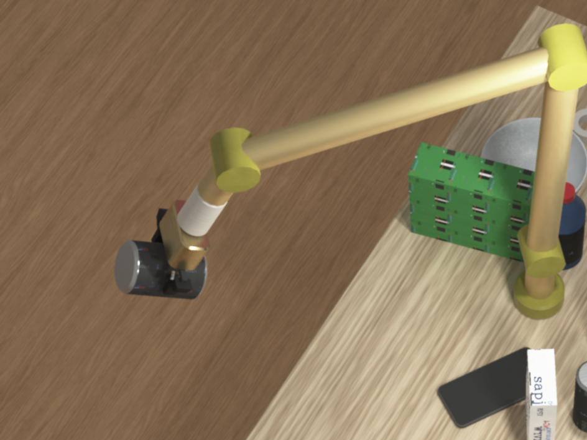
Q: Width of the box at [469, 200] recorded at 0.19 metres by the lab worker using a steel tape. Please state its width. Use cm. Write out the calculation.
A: Actual size ≈ 19.0 cm (as stated)
So the width is 19.0 cm.
